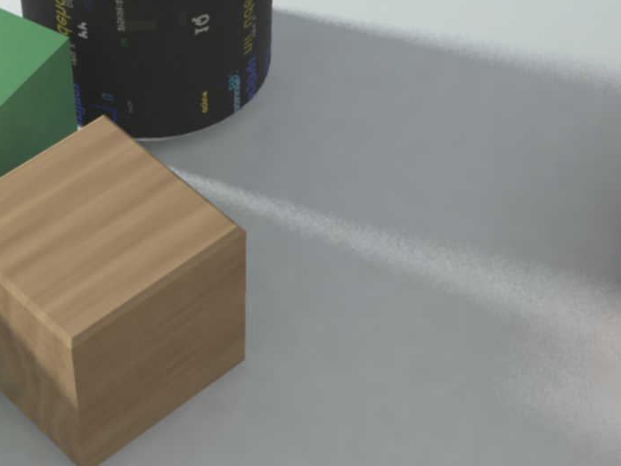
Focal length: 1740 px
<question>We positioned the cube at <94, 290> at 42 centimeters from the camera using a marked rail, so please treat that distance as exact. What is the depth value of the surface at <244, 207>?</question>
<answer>~51.6 centimeters</answer>
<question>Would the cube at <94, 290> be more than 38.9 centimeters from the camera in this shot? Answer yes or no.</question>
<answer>yes</answer>
